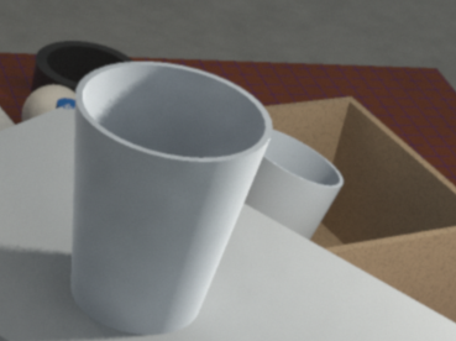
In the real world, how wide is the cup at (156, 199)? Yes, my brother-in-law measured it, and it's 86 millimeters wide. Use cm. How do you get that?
True size ≈ 8.6 cm (your figure)
There's nothing to calculate: the width is 8.6 cm.
